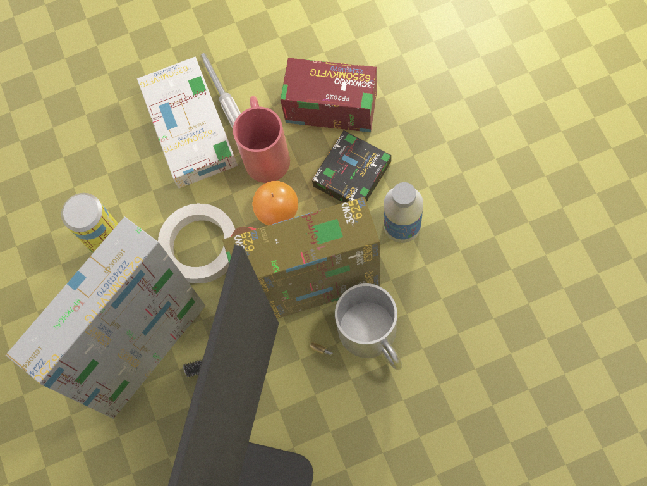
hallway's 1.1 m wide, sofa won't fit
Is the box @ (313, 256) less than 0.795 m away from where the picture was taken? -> no
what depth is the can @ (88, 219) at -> 1.169 m
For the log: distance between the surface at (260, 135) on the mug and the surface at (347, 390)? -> 0.377 m
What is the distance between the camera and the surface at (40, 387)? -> 1.242 m
